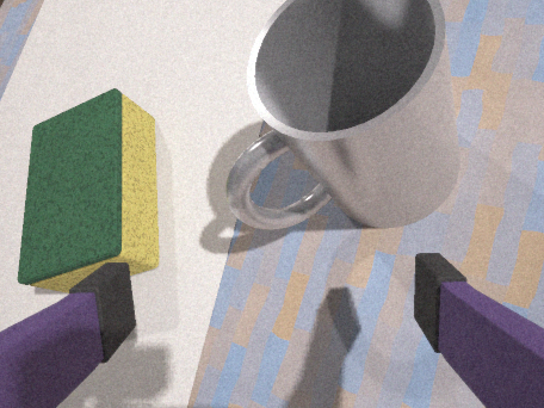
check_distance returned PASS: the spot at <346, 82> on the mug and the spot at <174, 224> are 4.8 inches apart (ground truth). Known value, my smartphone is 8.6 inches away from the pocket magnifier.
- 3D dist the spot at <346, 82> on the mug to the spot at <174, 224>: 4.8 inches
